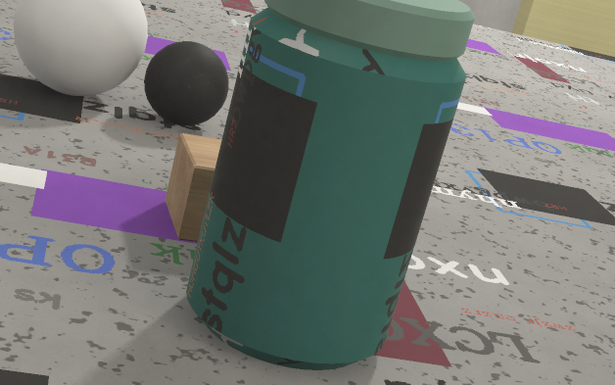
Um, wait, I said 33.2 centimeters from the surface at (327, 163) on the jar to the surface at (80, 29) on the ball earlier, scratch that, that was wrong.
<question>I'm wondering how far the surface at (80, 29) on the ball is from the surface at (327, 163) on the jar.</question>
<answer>24.5 centimeters</answer>
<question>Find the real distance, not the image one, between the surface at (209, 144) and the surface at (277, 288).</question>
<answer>12.1 centimeters</answer>
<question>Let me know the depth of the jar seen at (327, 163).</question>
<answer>31.3 centimeters</answer>
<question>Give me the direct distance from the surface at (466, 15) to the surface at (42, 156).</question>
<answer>21.8 centimeters</answer>
